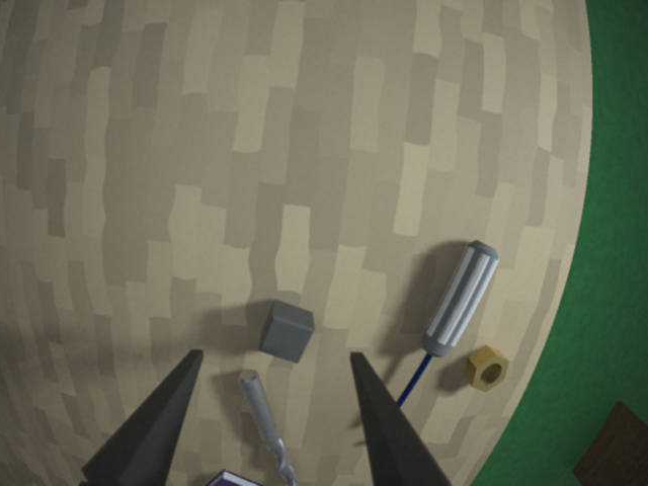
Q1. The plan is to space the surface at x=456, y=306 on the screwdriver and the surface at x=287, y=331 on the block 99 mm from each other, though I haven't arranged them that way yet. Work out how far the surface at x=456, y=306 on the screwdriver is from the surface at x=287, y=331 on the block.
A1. 88 mm.

